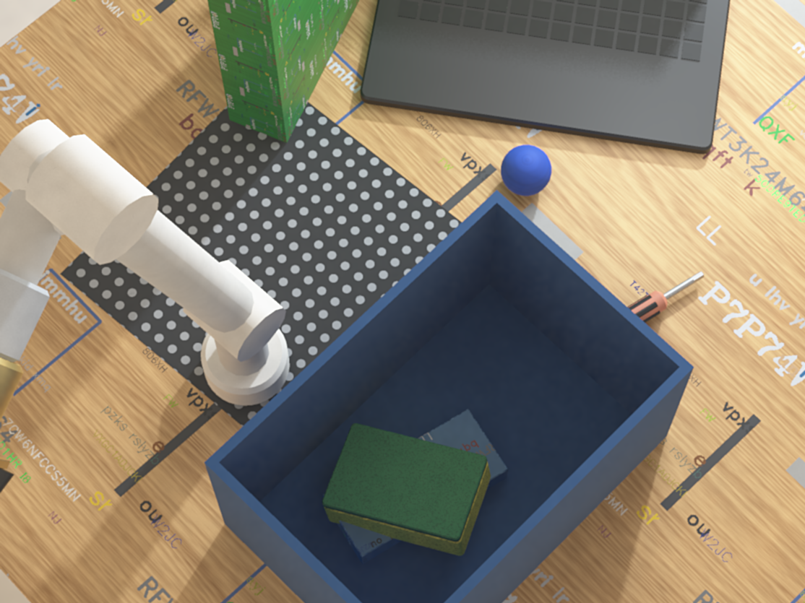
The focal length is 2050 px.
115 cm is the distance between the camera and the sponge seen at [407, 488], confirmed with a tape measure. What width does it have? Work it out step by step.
Depth = 115.0 cm (given)
Edges: (393, 537), (419, 439)
Span in the image = √((419 − 393)² + (537 − 439)²) = 101 px
Actual span = depth × span in the image / focal length = 115.0 × 101 / 2050 = 5.7 cm
